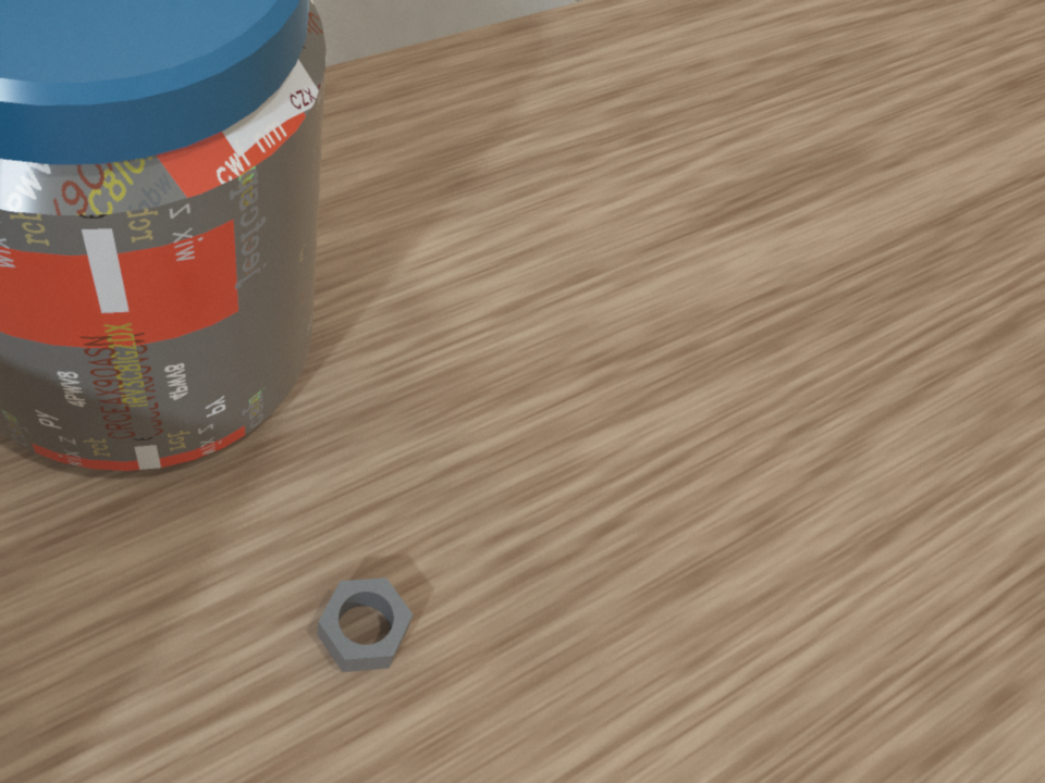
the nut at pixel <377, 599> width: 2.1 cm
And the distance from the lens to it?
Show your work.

True size ≈ 2.1 cm (as stated)
Edge pixels: (326, 606), (401, 642)
Size in pixels = √((401 - 326)² + (642 - 606)²) = 83 px
Focal length ≈ 1040 px
Depth = focal length · true size / size in pixels = 1040 · 2.1 / 83 = 26.3 cm
